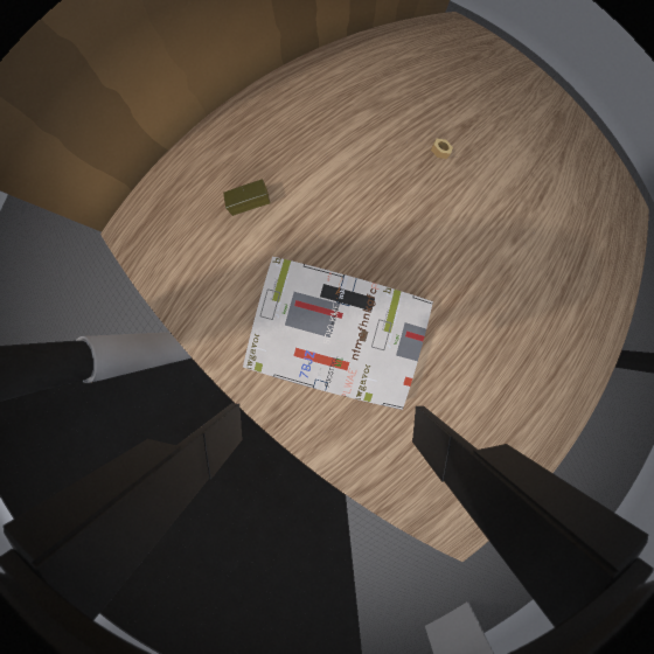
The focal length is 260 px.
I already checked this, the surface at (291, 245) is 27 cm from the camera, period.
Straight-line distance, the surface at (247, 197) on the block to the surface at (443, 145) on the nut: 25.8 cm.
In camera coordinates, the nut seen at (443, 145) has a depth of 26.2 cm.
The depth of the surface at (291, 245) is 27 cm.
